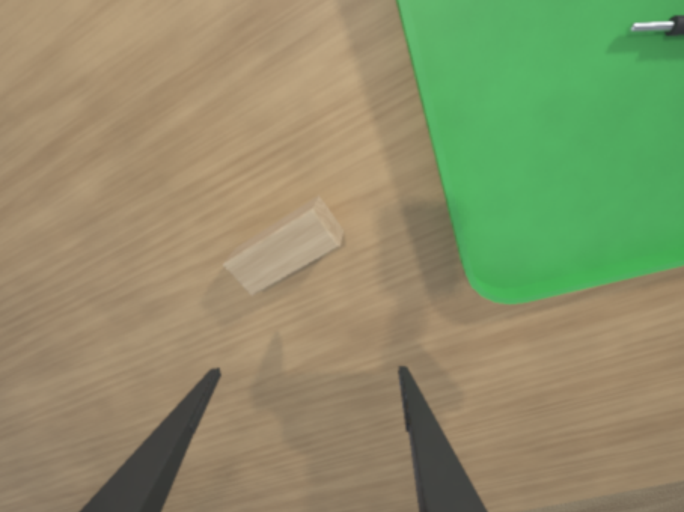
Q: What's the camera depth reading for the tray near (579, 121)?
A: 183 mm, roughly.
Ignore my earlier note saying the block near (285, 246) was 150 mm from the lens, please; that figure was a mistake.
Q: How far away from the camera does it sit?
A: Close to 210 mm.
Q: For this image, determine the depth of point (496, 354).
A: I'd say 264 mm.
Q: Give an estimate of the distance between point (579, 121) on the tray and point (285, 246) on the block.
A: Just about 174 mm.
